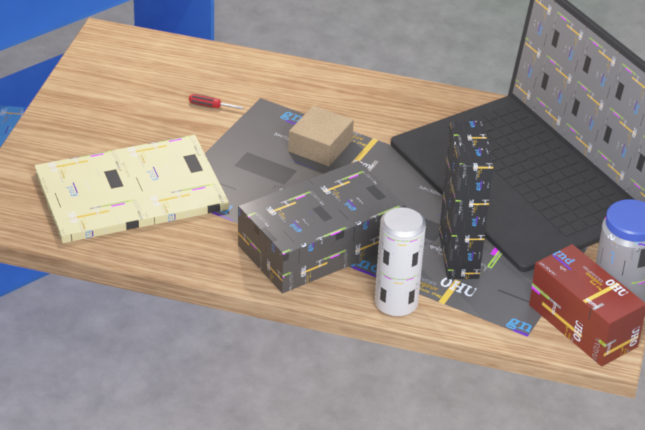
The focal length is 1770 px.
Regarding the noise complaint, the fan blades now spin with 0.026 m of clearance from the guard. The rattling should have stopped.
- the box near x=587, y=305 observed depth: 2.06 m
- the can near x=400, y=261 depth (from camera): 2.08 m
